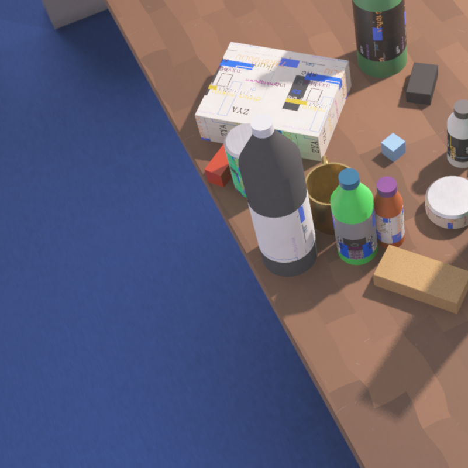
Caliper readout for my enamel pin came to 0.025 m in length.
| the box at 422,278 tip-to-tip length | 0.14 m |
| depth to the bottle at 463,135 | 1.68 m |
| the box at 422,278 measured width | 0.07 m |
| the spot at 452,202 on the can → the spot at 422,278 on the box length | 0.14 m |
